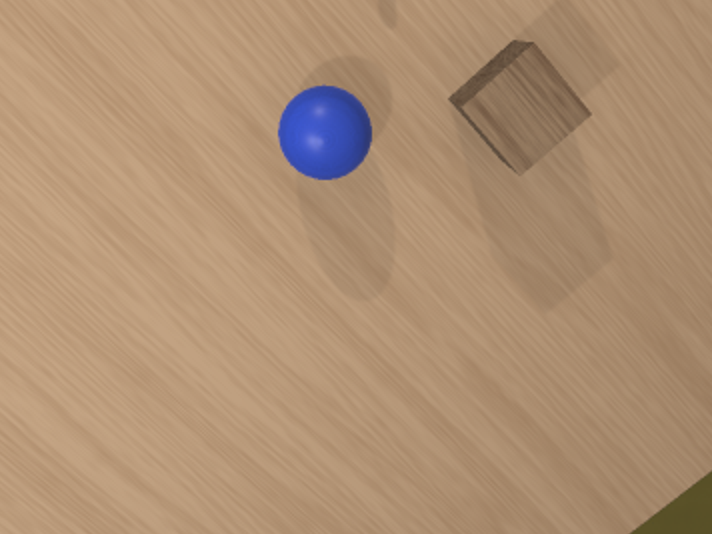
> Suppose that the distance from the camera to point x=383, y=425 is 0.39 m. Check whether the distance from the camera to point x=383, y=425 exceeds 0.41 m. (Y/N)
N
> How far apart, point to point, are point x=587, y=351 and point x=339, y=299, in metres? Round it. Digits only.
0.12
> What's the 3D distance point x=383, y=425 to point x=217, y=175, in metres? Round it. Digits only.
0.14
